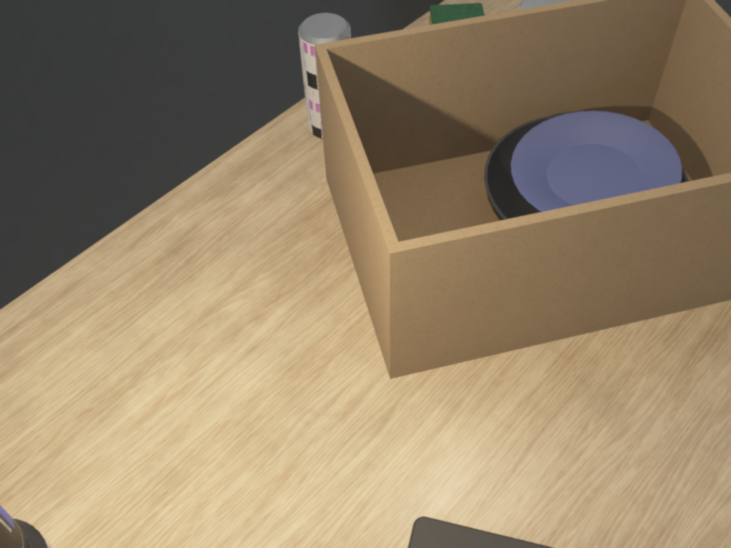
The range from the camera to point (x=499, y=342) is 70.5 centimetres.
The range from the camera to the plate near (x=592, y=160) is 81 centimetres.
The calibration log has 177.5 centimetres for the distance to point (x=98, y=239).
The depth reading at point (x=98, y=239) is 177.5 centimetres.
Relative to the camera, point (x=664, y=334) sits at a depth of 72.8 centimetres.
